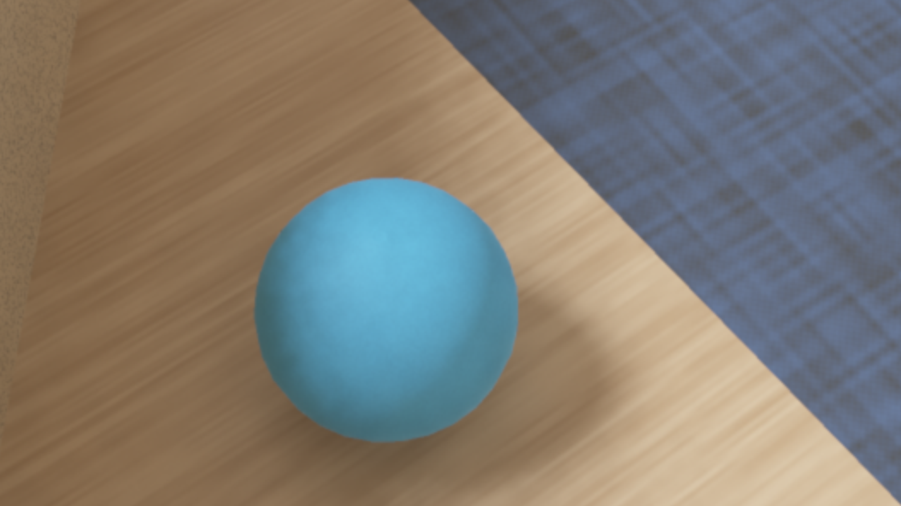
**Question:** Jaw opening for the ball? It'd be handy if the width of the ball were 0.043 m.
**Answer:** The true width of the ball is 0.054 m.

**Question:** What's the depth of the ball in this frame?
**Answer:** The distance from the camera to the ball is 0.321 m.

